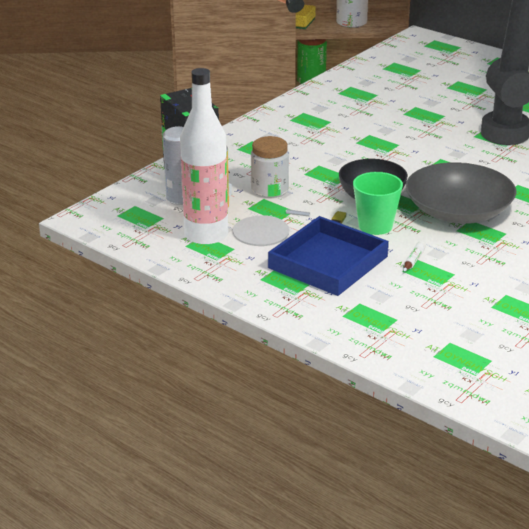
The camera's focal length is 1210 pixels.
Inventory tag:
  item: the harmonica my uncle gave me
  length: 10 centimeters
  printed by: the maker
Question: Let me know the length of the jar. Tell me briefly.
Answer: The longest visible dimension of the jar is 11 centimeters.

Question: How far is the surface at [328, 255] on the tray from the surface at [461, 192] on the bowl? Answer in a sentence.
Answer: Between the surface at [328, 255] on the tray and the surface at [461, 192] on the bowl, the distance is 32 centimeters.

